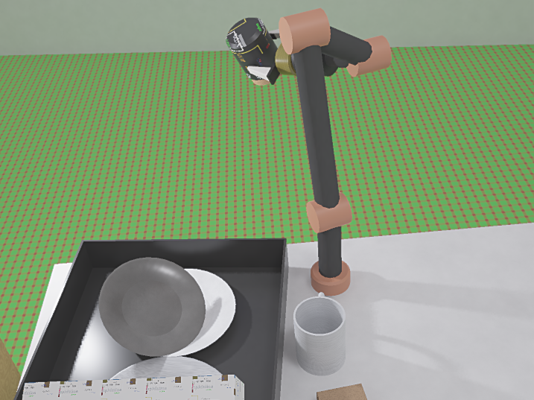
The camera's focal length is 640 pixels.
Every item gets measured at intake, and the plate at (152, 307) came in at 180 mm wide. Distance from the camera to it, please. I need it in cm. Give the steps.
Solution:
True span ≈ 18.0 cm (as stated)
Opposite edges: (99, 306), (205, 306)
Span in the image = 205 - 99 = 106 px
Distance = focal length * true span / span in the image = 640 * 18.0 / 106 = 108.7 cm
